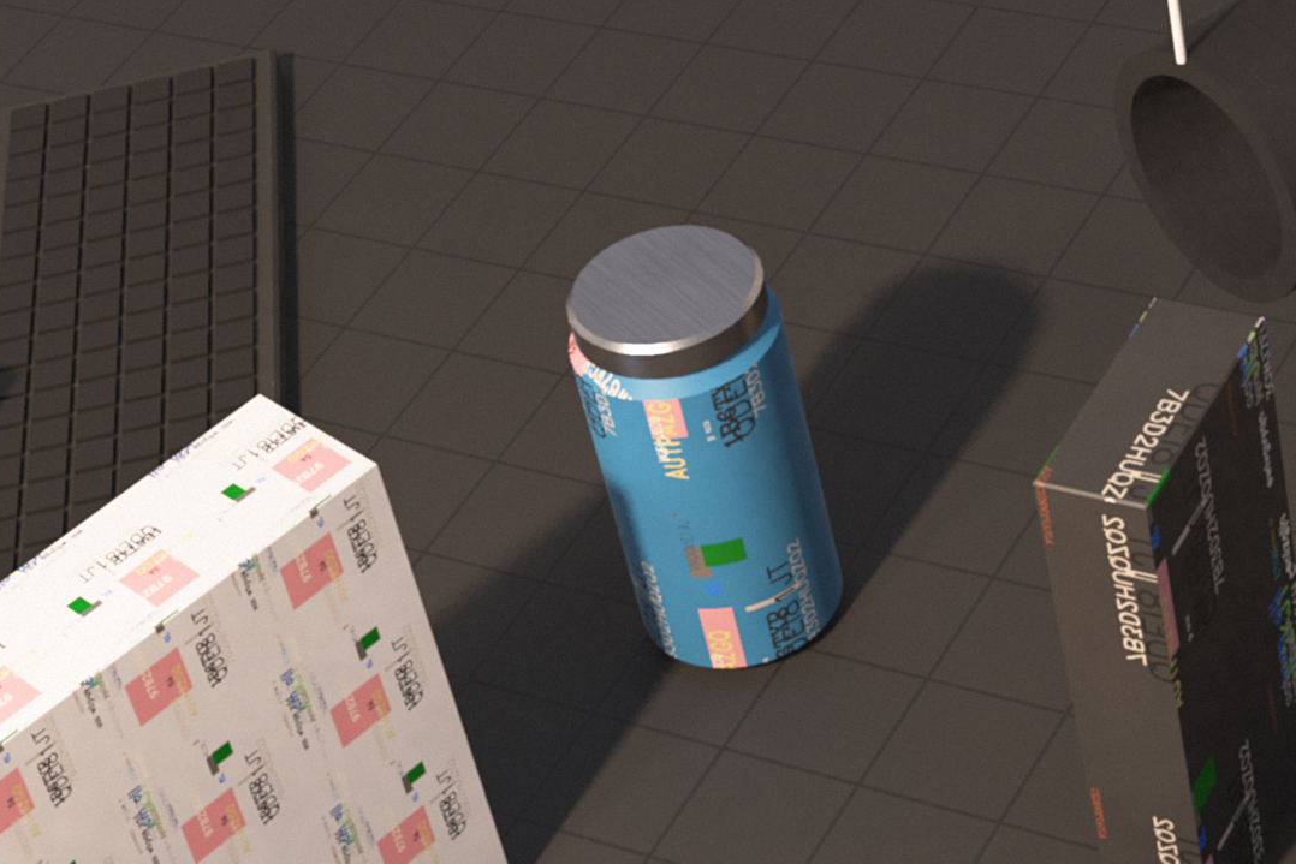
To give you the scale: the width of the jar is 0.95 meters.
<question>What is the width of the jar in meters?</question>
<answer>That 0.95 meters doesn't fit this picture. I'd estimate 0.07 meters.</answer>
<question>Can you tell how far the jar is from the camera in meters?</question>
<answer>approx. 1.27 meters</answer>
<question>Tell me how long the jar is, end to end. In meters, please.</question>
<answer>approx. 0.16 meters</answer>
